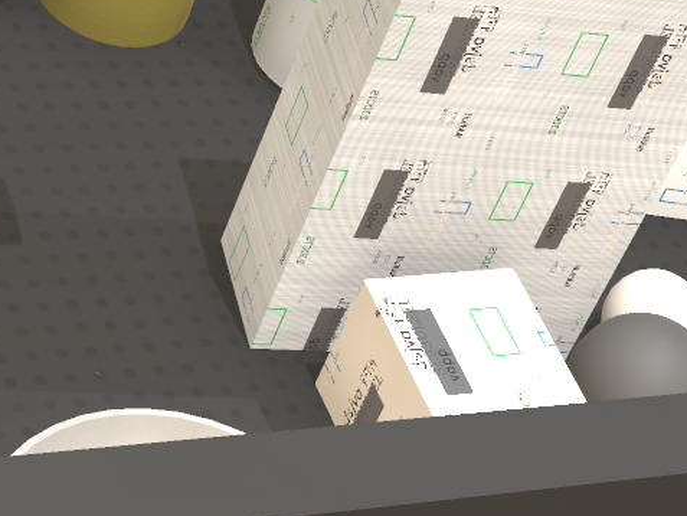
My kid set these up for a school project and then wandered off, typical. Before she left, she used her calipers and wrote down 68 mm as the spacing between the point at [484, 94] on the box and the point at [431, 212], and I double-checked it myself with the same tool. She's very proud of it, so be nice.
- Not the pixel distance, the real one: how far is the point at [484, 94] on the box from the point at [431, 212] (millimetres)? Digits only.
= 68
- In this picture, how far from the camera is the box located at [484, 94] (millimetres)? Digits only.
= 1074
